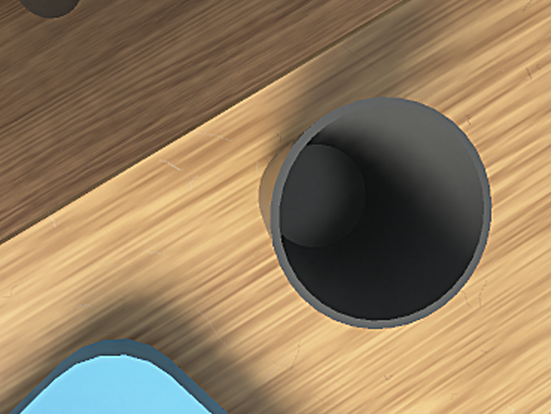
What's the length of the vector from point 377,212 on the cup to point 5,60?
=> 70.5cm
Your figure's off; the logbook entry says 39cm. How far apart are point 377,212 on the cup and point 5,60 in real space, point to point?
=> 39cm
